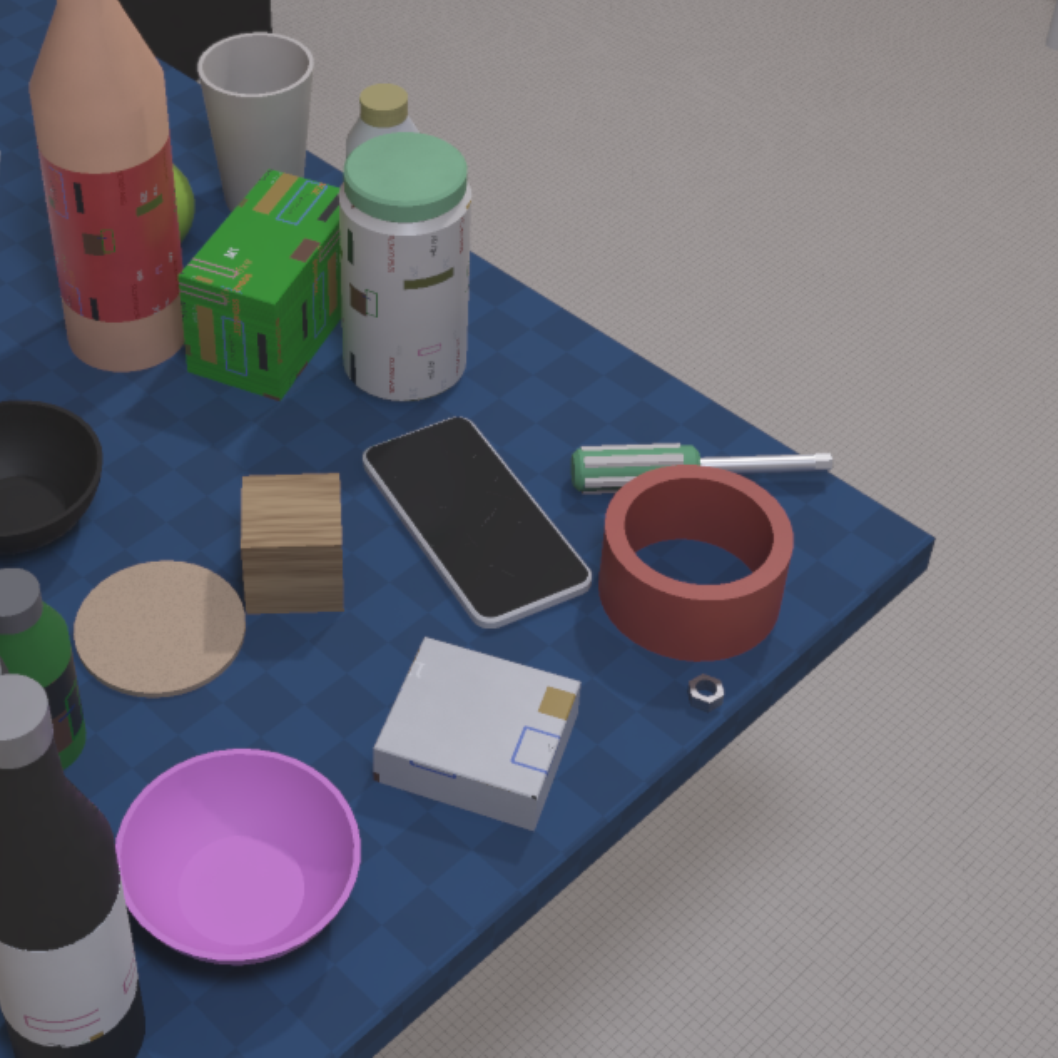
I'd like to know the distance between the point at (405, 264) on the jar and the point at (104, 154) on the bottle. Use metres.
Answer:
about 0.178 m
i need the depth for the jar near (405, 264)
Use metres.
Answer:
about 1.057 m
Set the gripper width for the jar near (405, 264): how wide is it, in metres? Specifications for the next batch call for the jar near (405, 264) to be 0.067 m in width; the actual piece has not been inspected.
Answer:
about 0.072 m
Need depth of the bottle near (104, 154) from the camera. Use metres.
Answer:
about 1.056 m
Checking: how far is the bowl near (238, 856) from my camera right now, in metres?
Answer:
about 0.903 m
